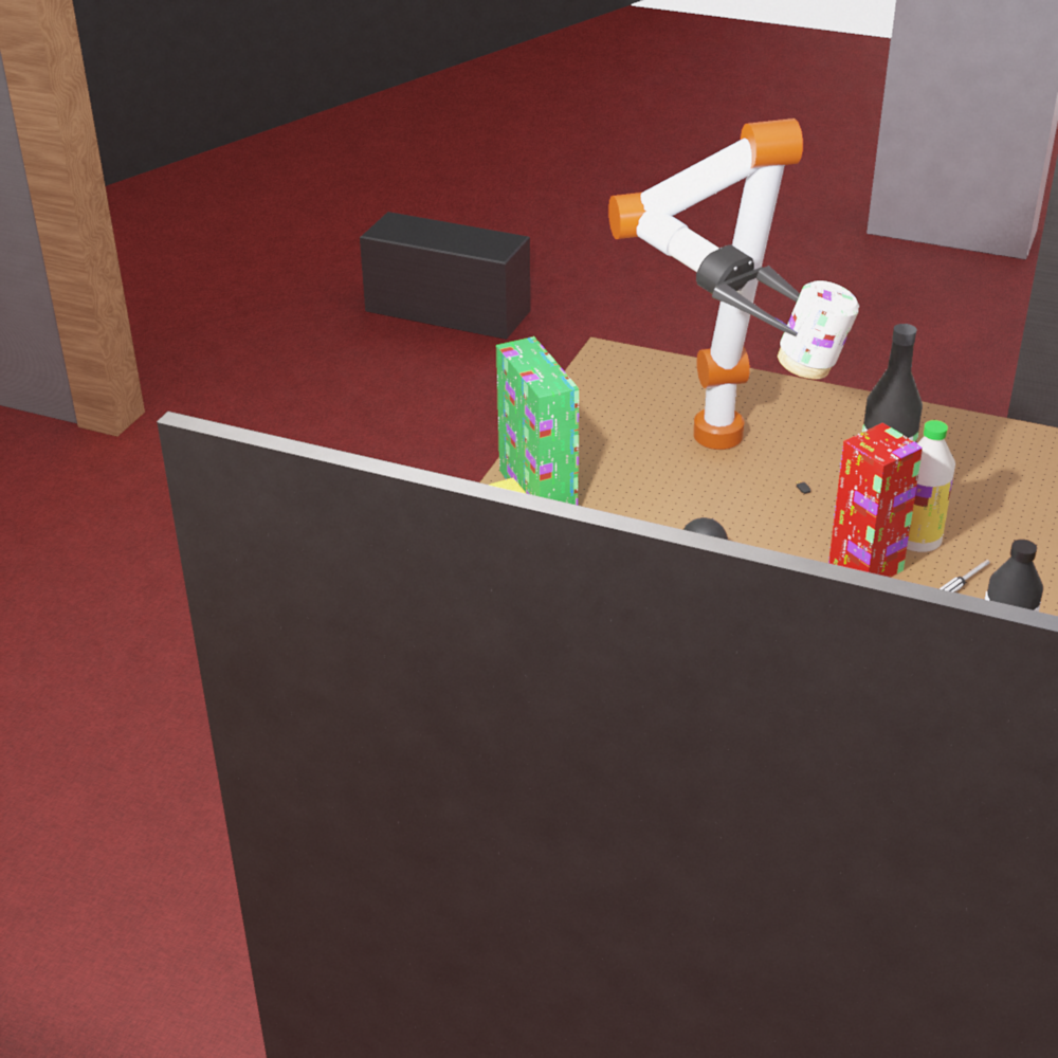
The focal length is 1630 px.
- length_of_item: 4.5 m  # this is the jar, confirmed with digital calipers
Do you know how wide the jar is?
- Approx. 0.07 m
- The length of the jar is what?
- Roughly 0.12 m. The 4.5 m figure must have the wrong number or unit.
